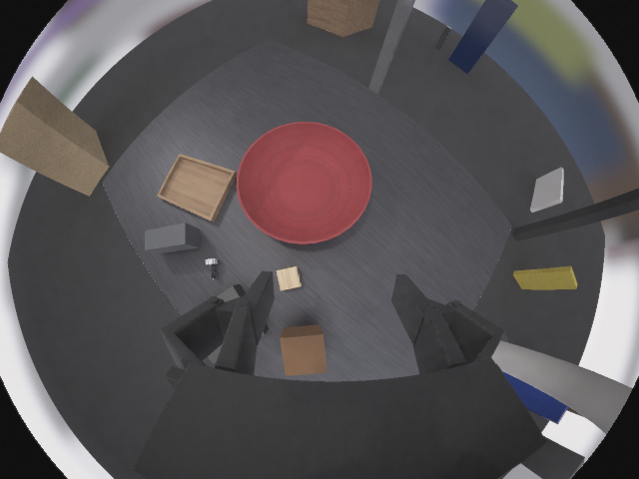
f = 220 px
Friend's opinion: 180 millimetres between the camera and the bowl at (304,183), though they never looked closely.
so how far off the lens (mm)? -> 321 millimetres
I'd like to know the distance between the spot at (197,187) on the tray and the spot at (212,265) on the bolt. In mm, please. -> 137 millimetres
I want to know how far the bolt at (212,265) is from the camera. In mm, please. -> 286 millimetres
